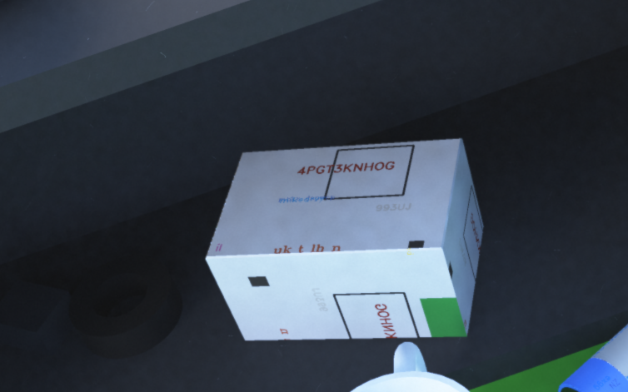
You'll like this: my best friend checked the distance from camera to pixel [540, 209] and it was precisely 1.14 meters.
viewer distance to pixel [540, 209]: 1.14 meters
